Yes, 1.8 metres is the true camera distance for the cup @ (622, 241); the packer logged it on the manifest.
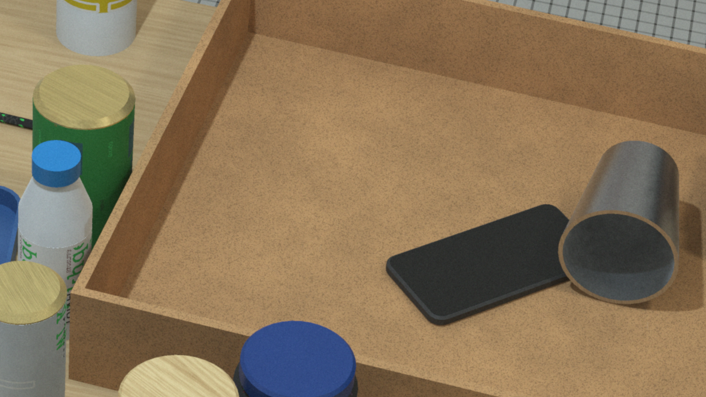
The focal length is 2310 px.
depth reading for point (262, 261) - 1.8 metres
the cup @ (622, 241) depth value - 1.8 metres
